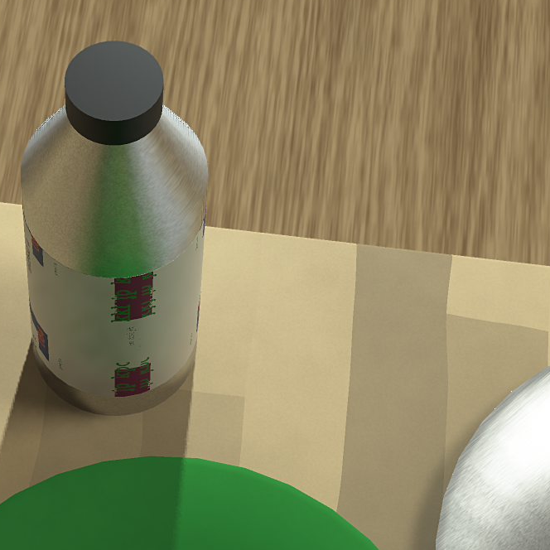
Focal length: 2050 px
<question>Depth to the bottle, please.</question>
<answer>Measured from the camera, the bottle is 642 millimeters away.</answer>
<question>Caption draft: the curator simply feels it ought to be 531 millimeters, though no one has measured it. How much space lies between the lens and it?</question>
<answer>The camera is separated from the bottle by 642 millimeters.</answer>
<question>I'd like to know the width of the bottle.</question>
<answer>The bottle has a width of 59 millimeters.</answer>
